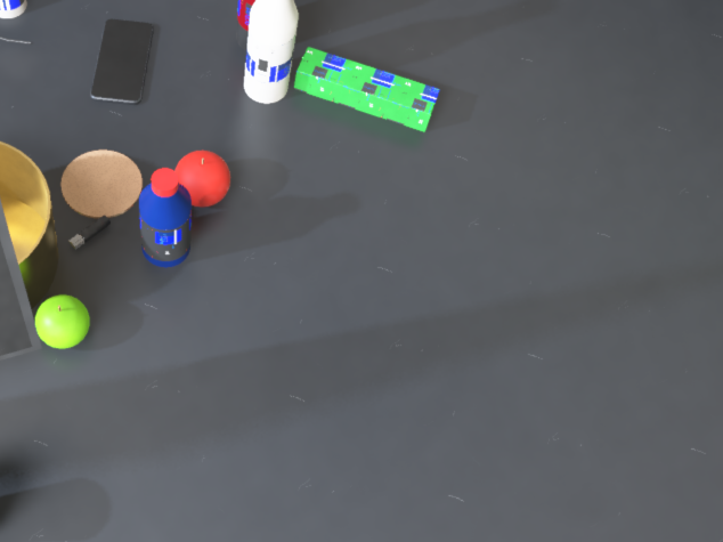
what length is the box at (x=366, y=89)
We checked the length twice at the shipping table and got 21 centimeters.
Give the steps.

Actual size = 21.0 cm (given)
So the length is 21.0 cm.
